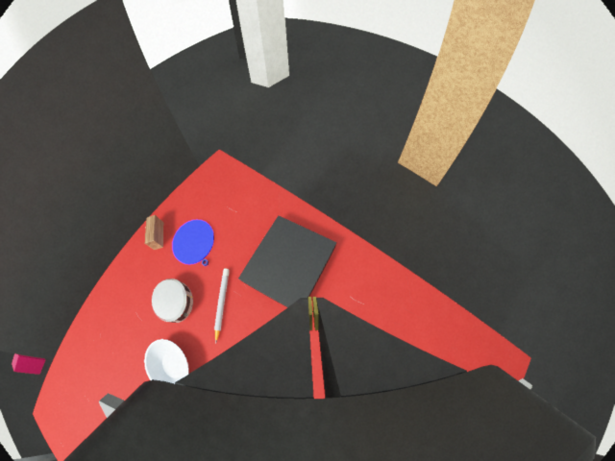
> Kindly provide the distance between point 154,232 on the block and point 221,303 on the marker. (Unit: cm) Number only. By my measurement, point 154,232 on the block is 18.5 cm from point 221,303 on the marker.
18.5
